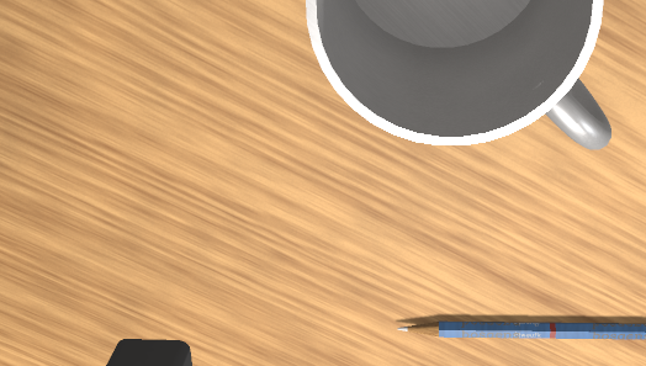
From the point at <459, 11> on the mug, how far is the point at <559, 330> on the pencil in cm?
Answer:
15.5 cm
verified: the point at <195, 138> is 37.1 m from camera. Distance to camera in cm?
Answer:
About 37.1 cm, going by the photo. Is 37.1 m a typo?
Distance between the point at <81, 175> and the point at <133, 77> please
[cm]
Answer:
5.3 cm
